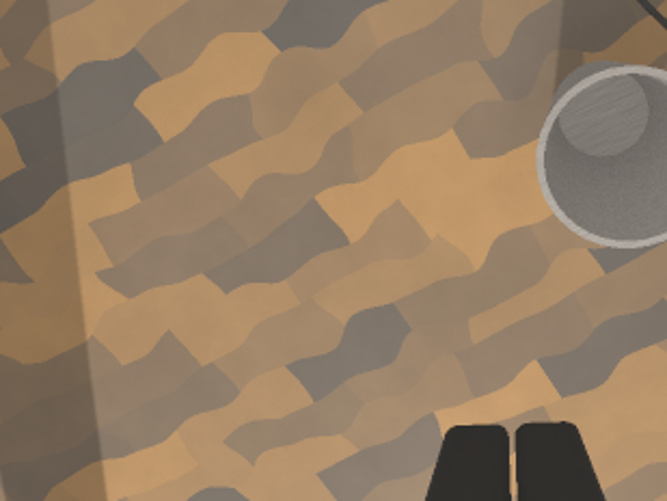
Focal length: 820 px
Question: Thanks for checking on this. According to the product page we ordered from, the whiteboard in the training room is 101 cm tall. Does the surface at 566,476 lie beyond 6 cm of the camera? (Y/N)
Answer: Y

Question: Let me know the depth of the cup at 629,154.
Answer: Roughly 38 cm from the viewpoint.

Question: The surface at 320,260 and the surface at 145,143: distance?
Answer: It comes to 11 cm.

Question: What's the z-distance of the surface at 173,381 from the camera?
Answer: 49 cm, roughly.

